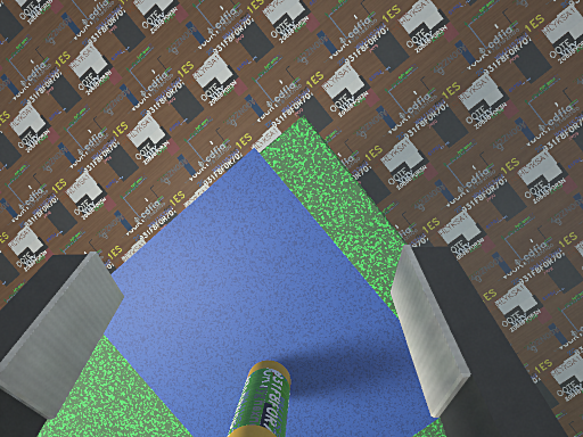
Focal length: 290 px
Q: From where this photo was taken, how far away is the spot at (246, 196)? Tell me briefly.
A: 30.4 cm, roughly.
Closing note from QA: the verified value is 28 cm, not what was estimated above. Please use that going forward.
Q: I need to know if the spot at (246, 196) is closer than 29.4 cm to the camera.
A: yes
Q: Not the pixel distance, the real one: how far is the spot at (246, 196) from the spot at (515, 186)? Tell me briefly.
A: 97.2 cm
